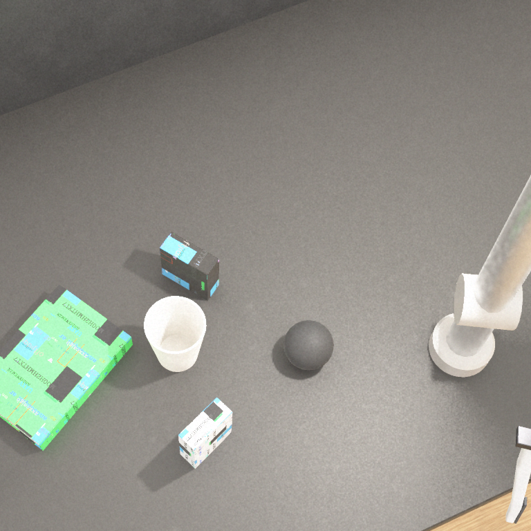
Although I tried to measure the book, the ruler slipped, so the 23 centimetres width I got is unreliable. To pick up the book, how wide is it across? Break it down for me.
Depth ≈ 136.7 cm
Edge pixels: (14, 334), (88, 396)
Apparent size = √((88 − 14)² + (396 − 334)²) = 97 px
Focal length ≈ 1020 px
Actual size = depth × apparent size ÷ focal length = 136.7 × 97 ÷ 1020 = 13.0 cm
